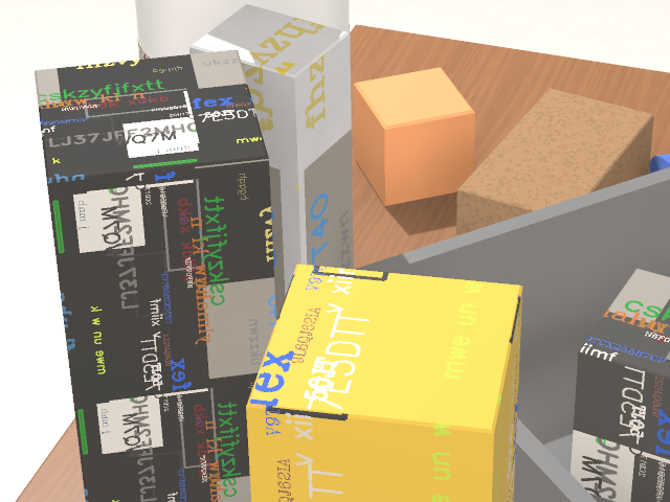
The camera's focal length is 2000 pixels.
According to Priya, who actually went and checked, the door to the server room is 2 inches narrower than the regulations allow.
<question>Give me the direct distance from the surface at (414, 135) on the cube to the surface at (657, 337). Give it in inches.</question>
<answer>9</answer>
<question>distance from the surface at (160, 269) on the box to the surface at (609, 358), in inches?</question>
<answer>8</answer>
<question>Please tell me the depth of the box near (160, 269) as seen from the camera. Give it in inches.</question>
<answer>27</answer>
